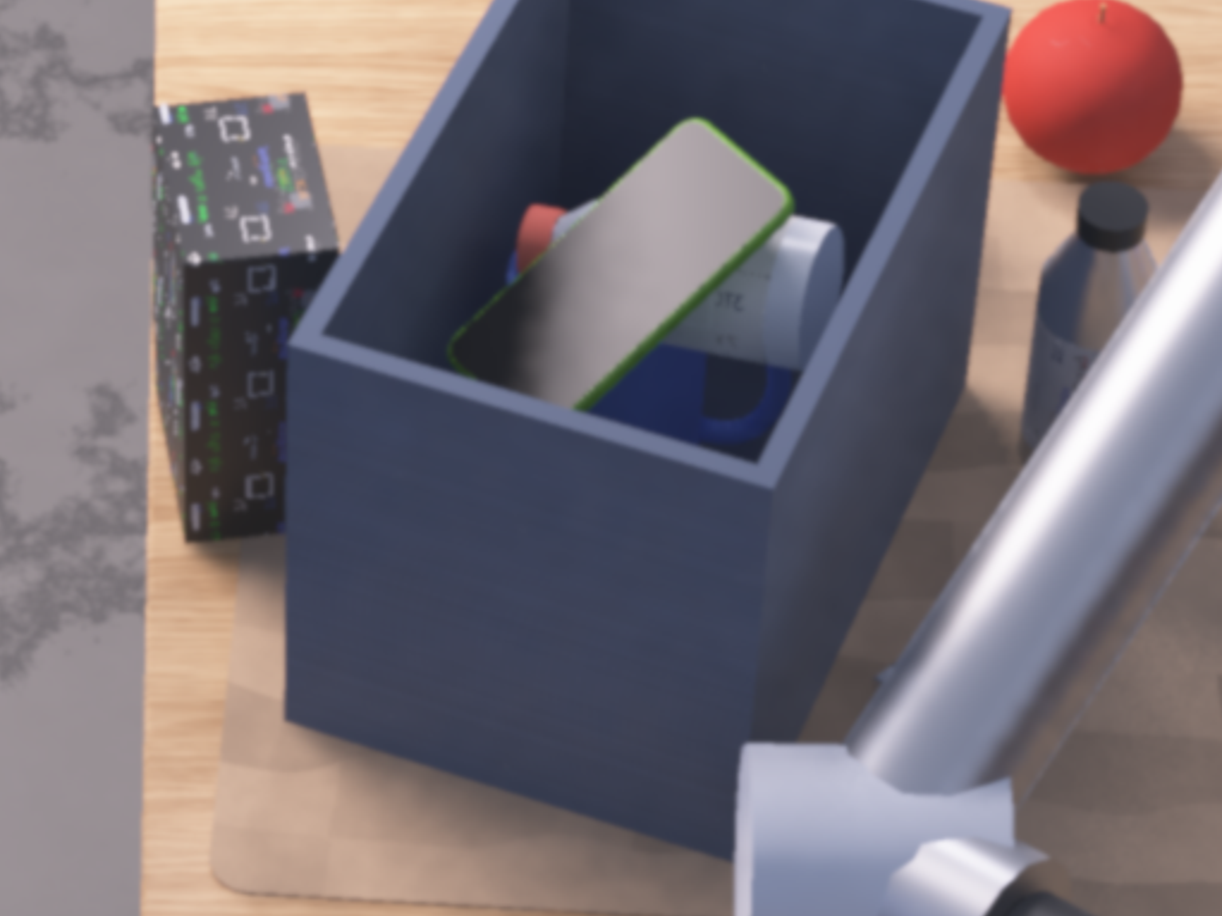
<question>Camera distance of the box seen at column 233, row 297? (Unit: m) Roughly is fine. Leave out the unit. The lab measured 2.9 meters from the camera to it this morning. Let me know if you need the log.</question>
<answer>2.9</answer>
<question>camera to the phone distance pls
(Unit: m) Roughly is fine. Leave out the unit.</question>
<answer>2.9</answer>
